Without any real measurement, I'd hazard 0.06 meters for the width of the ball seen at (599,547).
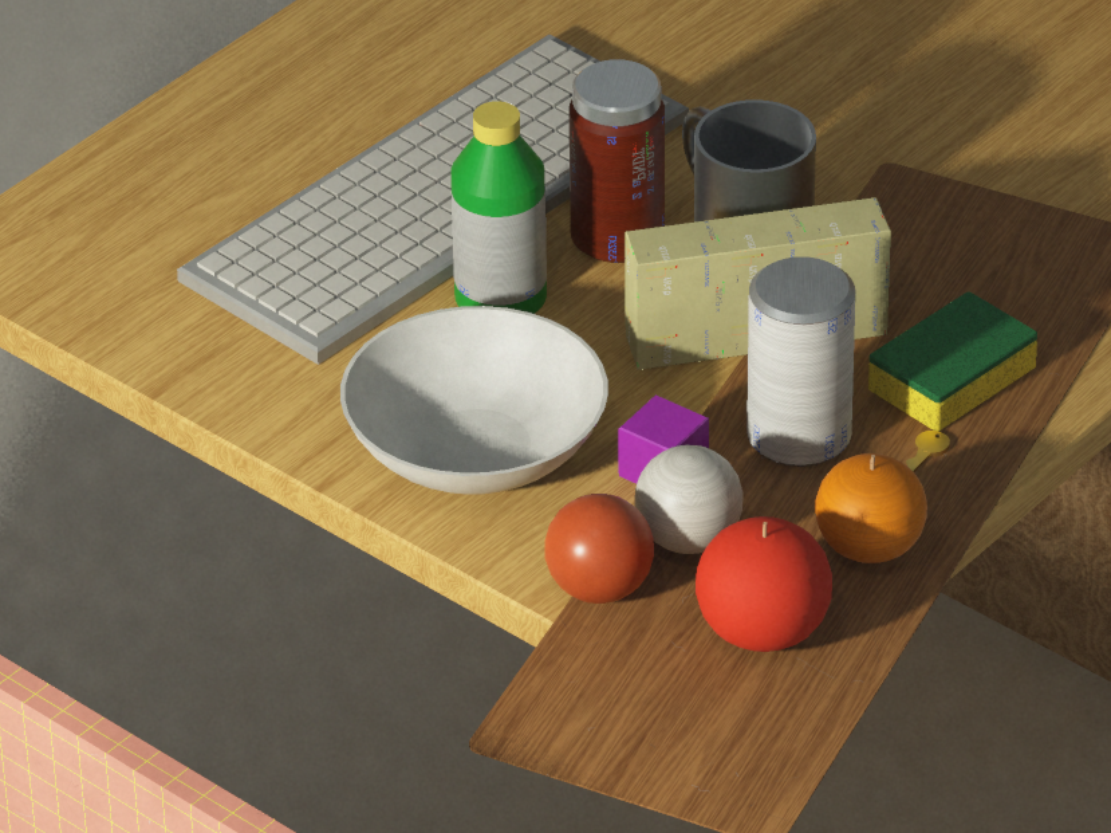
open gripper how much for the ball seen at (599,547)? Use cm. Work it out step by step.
Depth: about 316.0 cm
Edges: (544, 548), (653, 548)
Size in pixels = 653 - 544 = 109 px
Focal length: about 5240 px
Actual size = depth * size in pixels / focal length = 316.0 * 109 / 5240 = 6.6 cm
